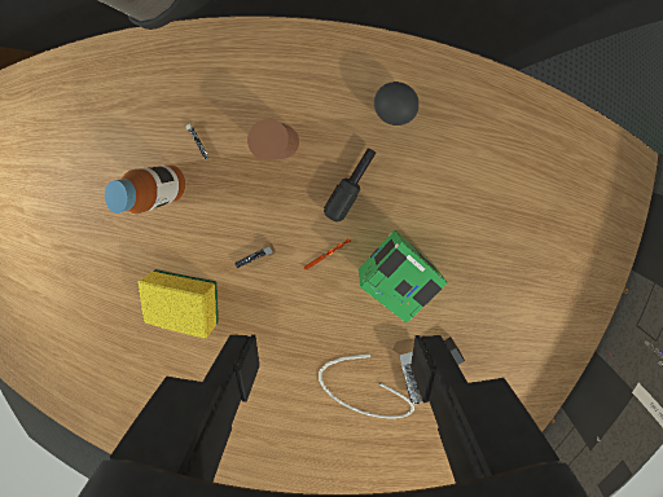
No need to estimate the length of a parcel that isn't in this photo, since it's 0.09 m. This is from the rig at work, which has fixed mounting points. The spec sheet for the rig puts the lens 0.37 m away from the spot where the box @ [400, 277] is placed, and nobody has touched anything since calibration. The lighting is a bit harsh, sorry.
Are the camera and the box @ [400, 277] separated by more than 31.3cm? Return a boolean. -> True
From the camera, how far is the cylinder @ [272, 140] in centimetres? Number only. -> 31.2
